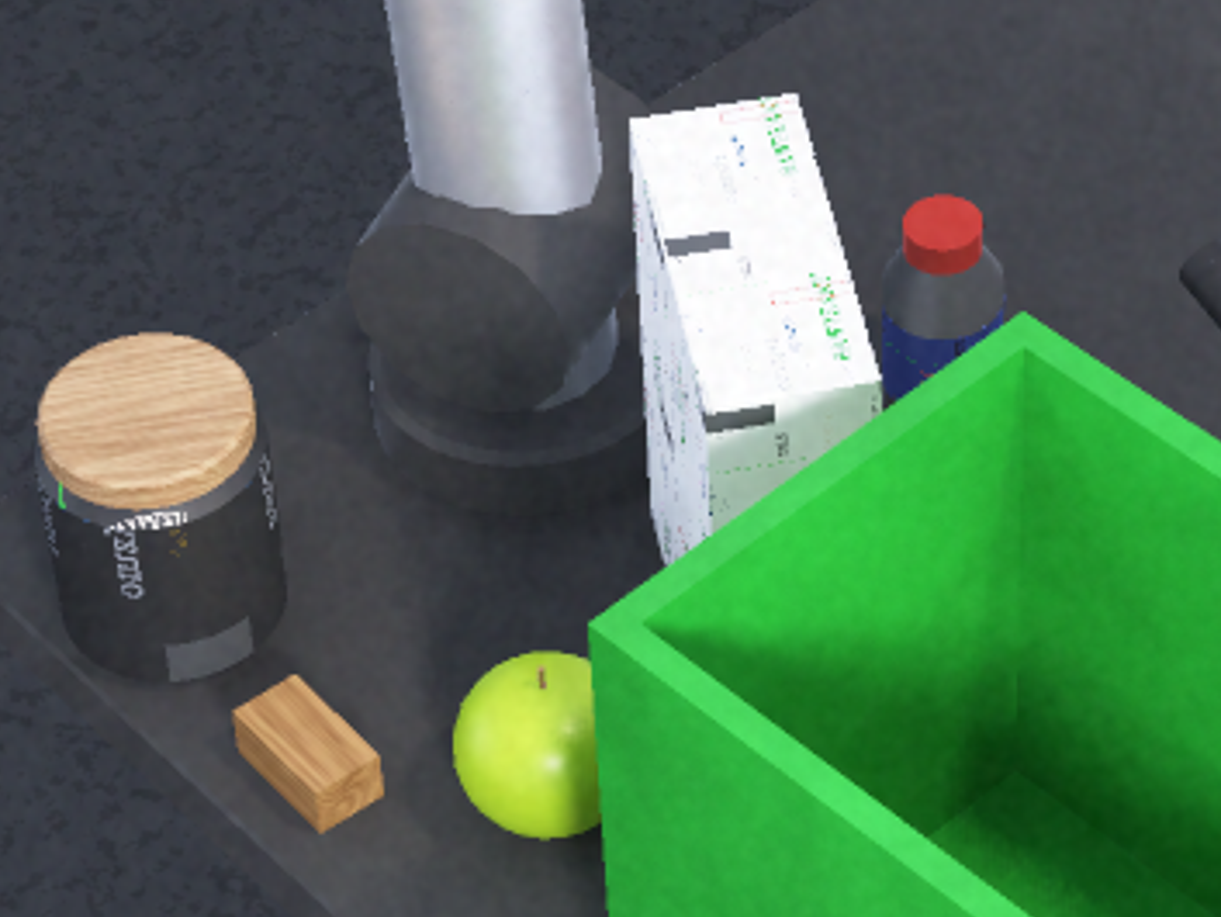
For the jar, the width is 0.08 m.
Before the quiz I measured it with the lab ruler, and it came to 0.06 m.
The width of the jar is 0.06 m.
